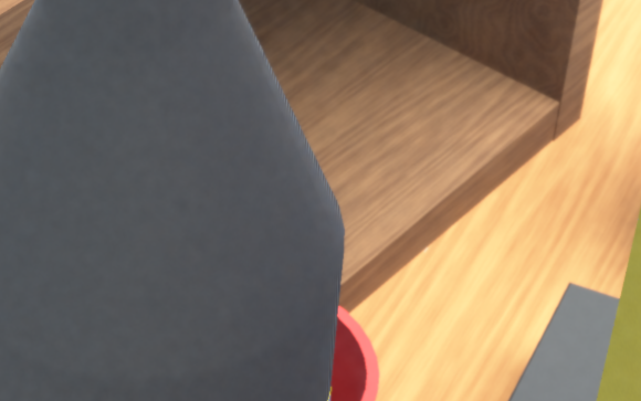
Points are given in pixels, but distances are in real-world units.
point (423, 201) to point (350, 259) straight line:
36 mm
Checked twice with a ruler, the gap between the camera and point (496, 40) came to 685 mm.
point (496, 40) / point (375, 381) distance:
221 mm
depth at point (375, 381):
492 mm
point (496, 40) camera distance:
685 mm
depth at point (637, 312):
334 mm
